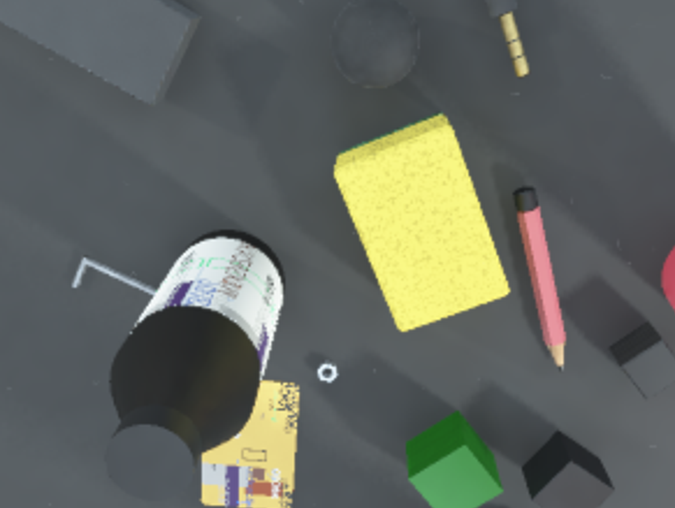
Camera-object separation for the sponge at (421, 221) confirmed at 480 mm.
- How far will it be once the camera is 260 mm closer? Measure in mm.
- 220 mm
